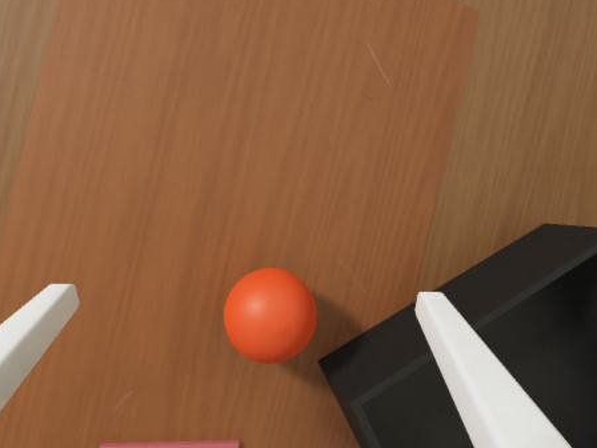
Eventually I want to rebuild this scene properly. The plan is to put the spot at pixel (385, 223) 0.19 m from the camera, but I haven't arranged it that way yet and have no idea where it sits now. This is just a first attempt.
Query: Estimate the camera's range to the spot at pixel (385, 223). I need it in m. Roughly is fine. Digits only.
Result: 0.22
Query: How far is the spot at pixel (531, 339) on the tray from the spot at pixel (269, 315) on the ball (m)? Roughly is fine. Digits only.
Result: 0.18
